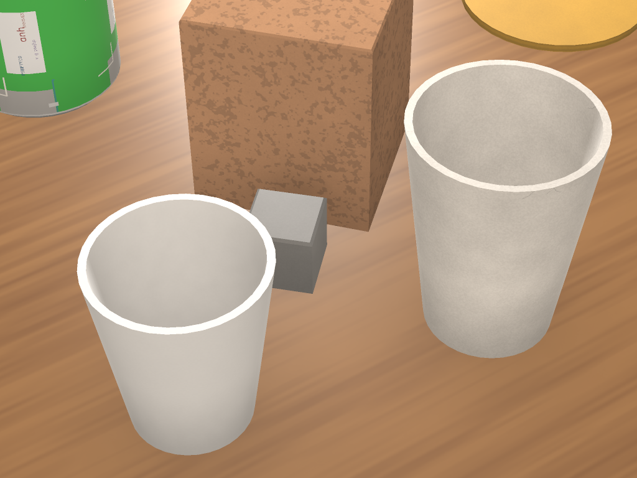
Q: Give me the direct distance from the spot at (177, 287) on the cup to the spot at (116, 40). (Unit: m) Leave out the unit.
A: 0.183
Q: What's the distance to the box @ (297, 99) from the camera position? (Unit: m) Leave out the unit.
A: 0.562
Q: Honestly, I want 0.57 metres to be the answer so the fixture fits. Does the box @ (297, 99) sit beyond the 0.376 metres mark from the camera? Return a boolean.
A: True
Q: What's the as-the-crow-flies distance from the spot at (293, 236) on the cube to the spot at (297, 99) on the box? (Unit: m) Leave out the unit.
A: 0.054
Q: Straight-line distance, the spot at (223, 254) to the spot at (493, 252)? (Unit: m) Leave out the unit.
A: 0.097
